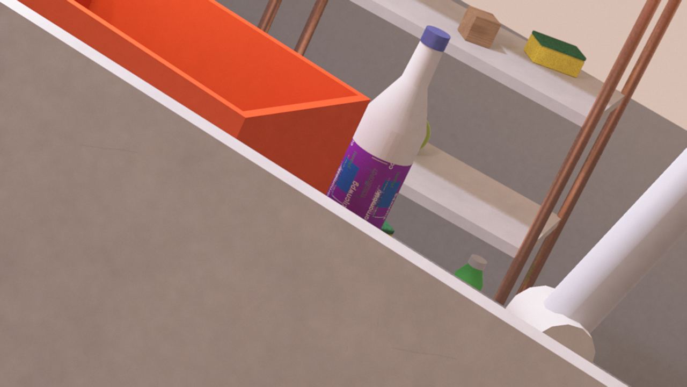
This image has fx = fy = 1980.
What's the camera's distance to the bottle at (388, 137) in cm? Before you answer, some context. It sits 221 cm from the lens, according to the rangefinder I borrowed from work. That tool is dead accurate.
221
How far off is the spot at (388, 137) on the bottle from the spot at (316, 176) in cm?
11
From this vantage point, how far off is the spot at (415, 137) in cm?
222
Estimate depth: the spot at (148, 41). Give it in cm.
228
